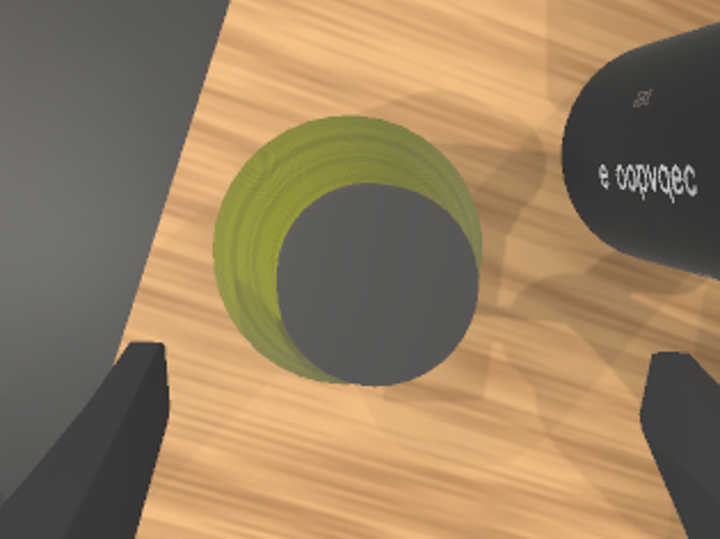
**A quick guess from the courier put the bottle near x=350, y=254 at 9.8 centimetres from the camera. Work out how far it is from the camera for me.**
11.9 centimetres

